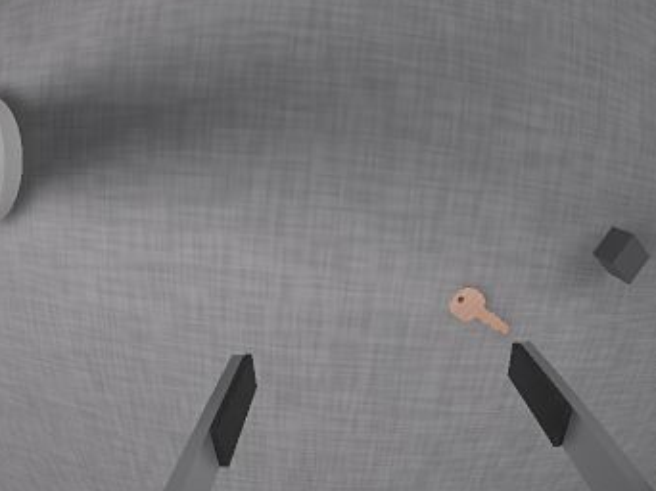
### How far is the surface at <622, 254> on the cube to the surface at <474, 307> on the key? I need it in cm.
9.3 cm

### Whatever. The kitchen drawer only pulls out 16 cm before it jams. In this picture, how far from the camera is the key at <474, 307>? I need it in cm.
21.3 cm

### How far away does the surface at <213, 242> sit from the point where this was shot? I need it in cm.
21.1 cm

